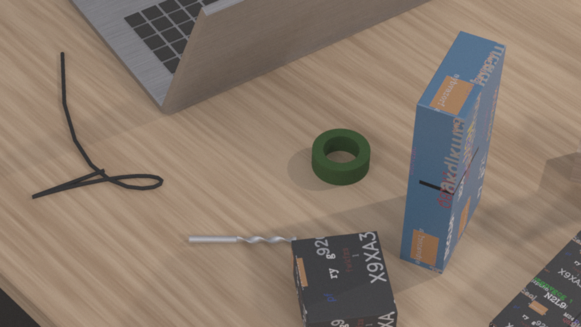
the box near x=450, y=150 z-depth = 102 cm
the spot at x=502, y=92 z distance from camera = 127 cm
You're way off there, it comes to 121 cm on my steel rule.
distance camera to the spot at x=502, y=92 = 121 cm
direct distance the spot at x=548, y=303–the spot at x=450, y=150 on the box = 15 cm
